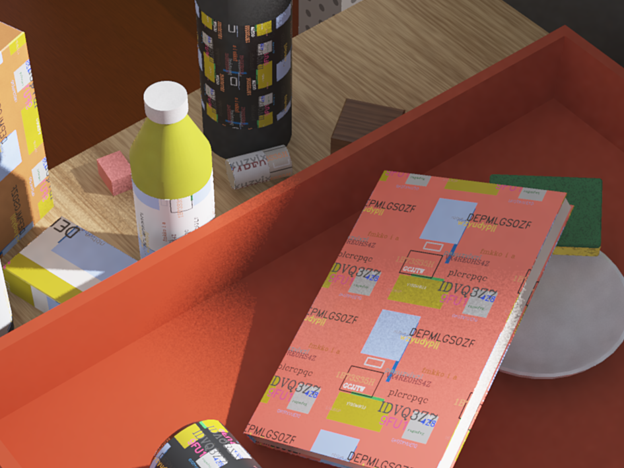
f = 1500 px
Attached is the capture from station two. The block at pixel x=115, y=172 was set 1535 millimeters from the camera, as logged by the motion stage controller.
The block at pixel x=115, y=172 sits 1535 millimeters from the camera.
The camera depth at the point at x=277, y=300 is 1448 millimeters.
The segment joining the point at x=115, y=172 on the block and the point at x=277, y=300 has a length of 227 millimeters.
